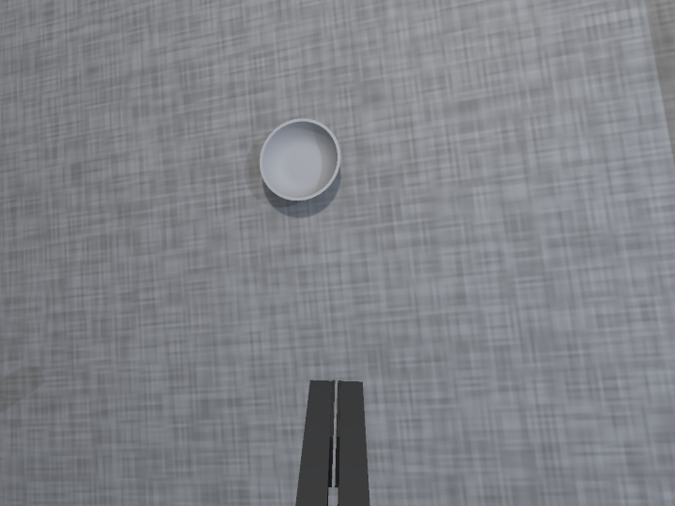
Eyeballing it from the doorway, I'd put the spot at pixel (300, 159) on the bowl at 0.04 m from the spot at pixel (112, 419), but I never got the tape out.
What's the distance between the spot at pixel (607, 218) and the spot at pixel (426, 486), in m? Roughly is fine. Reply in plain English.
My estimate is 0.29 m.
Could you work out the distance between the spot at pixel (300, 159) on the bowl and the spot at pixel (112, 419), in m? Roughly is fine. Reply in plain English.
It comes to 0.34 m.
